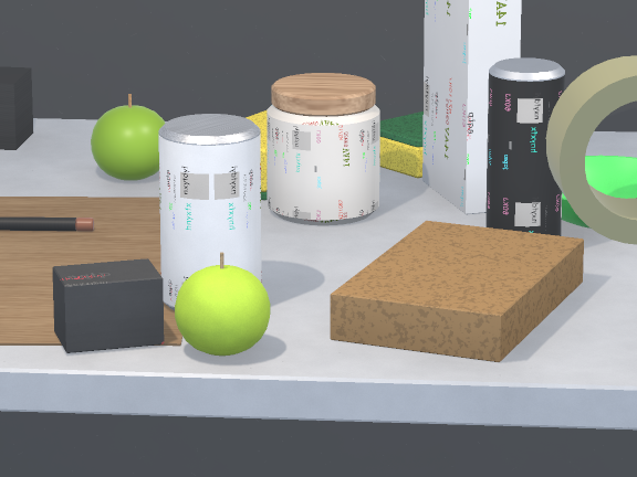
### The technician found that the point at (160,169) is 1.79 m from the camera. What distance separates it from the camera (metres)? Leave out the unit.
1.79

